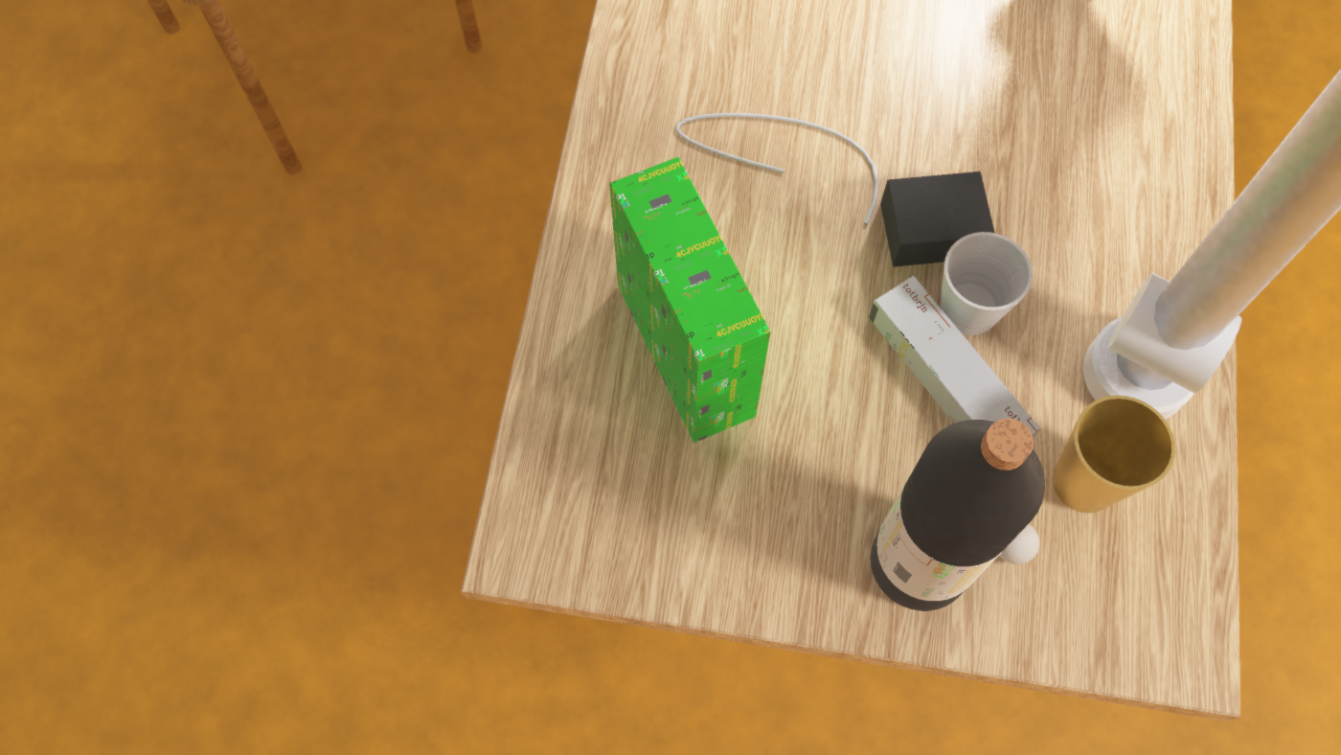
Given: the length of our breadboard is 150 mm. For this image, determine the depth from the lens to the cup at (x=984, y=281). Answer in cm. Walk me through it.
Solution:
Real size ≈ 8.8 cm
Edges: (944, 312), (1017, 244)
Size in the image = √((1017 - 944)² + (312 - 244)²) = 100 px
Focal length ≈ 1250 px
Distance from the camera = focal length × real size / size in the image = 1250 × 8.8 / 100 = 110.0 cm
